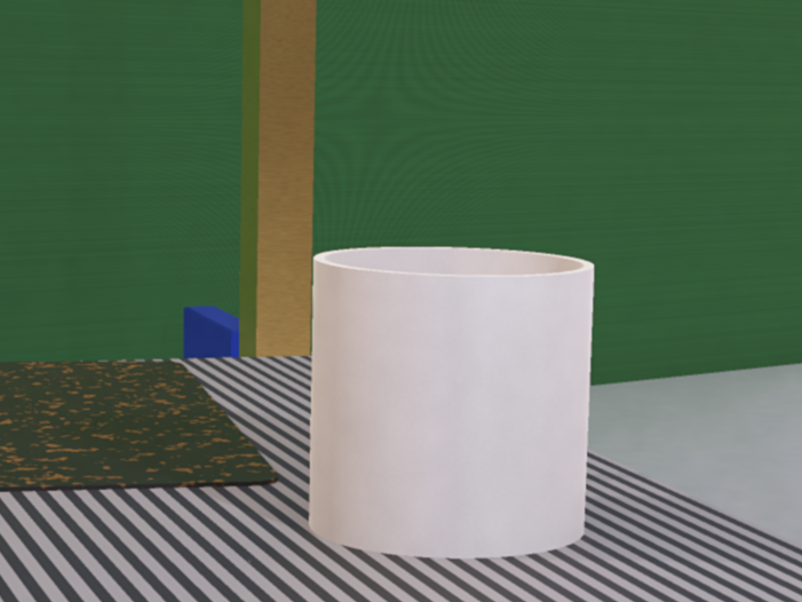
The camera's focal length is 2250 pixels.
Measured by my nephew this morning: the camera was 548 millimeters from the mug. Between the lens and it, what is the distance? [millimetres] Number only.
548
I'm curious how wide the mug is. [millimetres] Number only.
70
